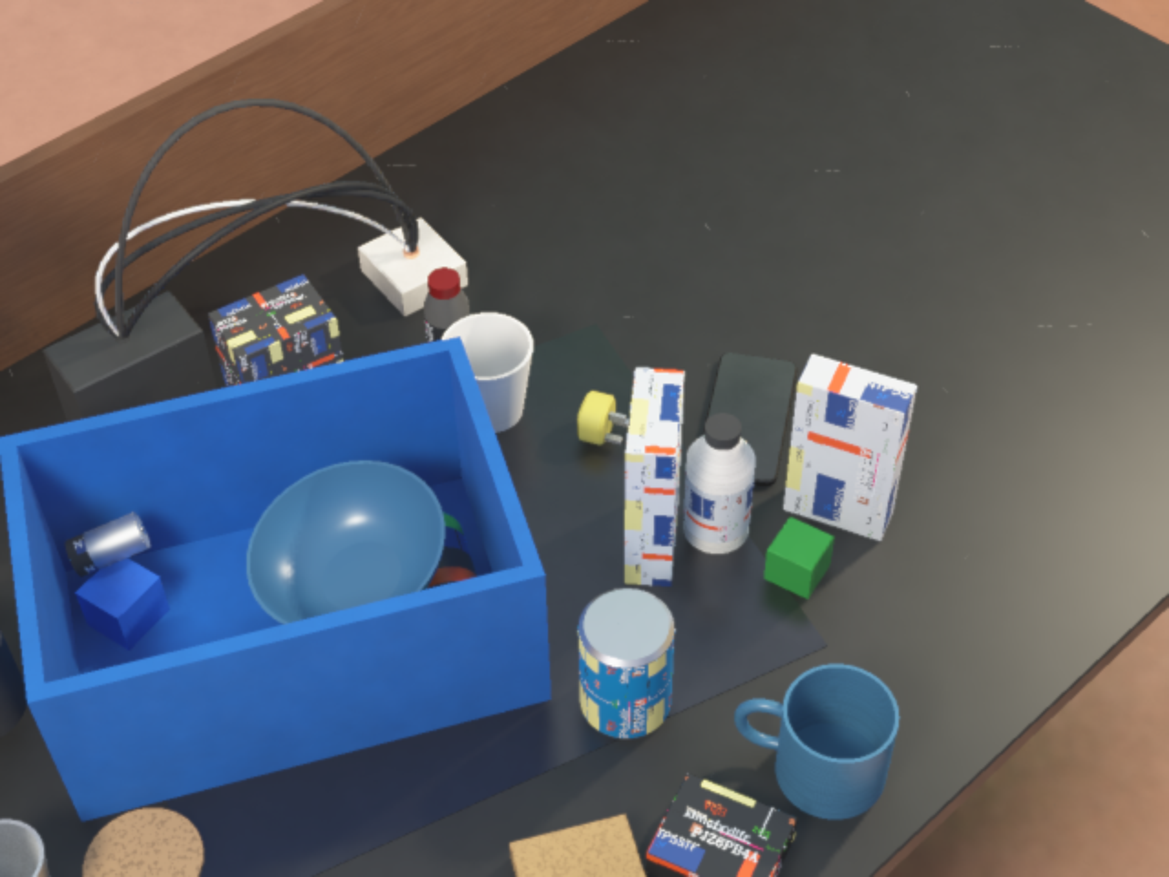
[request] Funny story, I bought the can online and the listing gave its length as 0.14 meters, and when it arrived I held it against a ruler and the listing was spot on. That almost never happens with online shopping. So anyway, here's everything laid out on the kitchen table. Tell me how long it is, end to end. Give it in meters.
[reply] 0.14 meters
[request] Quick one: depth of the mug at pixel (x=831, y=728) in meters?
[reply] 1.62 meters
